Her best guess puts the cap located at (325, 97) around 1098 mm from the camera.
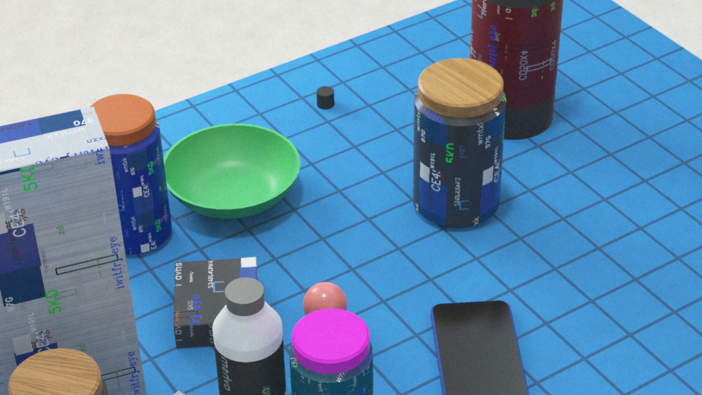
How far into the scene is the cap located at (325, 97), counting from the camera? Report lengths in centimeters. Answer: 151.7 centimetres
